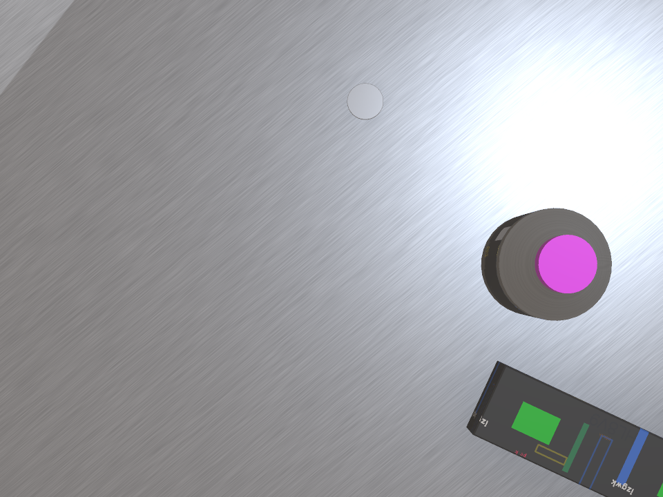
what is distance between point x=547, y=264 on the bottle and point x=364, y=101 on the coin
About 0.183m
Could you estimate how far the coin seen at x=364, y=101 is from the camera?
About 0.827m
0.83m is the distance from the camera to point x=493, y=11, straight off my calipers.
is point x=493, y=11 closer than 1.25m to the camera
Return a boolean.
True
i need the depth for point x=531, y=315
About 0.749m
